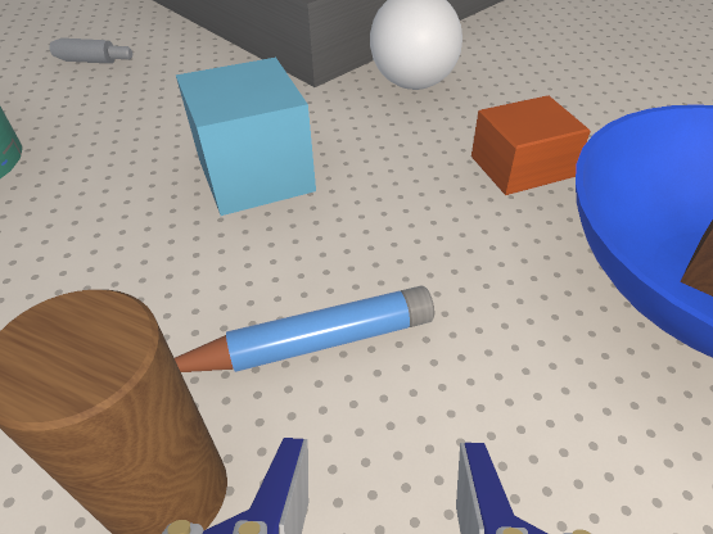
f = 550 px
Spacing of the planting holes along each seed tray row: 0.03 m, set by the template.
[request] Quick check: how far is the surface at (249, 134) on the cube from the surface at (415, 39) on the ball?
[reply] The surface at (249, 134) on the cube and the surface at (415, 39) on the ball are 0.125 m apart.
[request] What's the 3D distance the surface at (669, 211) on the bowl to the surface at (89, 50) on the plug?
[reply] The direct distance between the surface at (669, 211) on the bowl and the surface at (89, 50) on the plug works out to 0.362 m.
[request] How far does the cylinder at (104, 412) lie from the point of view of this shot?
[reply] The cylinder at (104, 412) is at a depth of 0.111 m.
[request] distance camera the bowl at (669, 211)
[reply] The bowl at (669, 211) is at a depth of 0.256 m.
